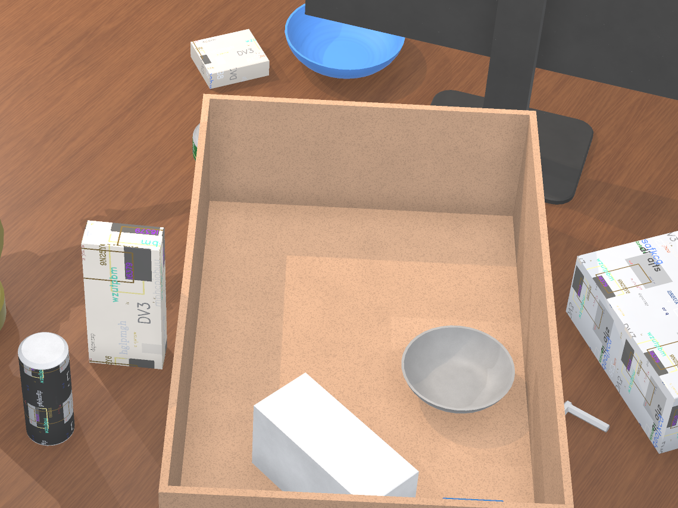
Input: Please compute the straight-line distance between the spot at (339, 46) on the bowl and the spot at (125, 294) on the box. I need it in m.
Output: Around 0.66 m
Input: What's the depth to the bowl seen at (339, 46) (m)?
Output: Around 2.48 m
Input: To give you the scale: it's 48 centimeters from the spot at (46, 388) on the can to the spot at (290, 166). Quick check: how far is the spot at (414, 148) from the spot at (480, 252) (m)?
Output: Around 0.16 m
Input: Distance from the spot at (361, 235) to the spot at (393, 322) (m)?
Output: Around 0.15 m
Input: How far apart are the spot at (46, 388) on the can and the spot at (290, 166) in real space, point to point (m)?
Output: 0.48 m
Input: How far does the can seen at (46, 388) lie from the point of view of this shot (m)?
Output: Around 1.9 m
